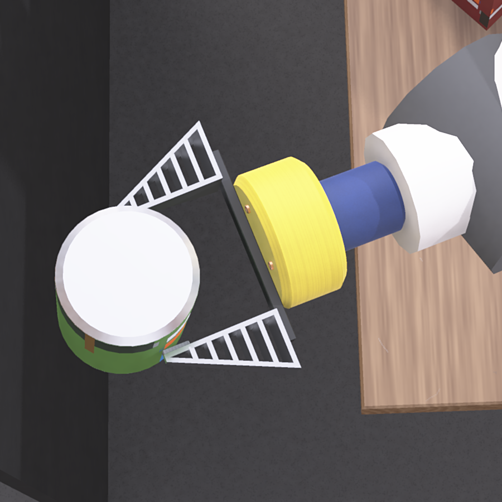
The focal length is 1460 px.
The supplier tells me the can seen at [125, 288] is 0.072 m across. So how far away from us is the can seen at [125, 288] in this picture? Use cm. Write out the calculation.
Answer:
Actual size ≈ 7.2 cm, as given
Edges: (56, 289), (198, 289)
Apparent size = 198 − 56 = 142 px
Depth = focal length × actual size / apparent size = 1460 × 7.2 / 142 = 74.0 cm
